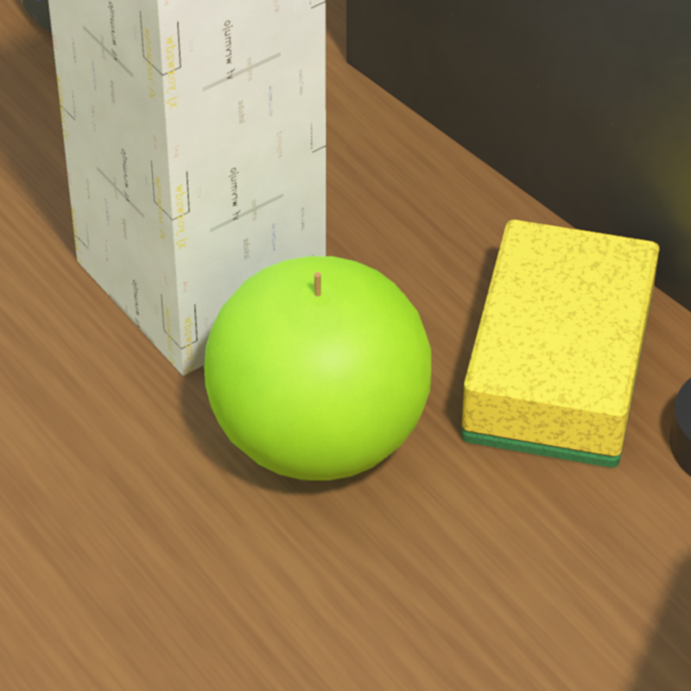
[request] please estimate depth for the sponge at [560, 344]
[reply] 90.1 cm
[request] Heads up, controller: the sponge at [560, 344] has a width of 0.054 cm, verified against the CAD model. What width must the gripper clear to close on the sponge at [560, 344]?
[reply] It looks closer to 6.2 cm, so I'd double-check that 0.054 cm.
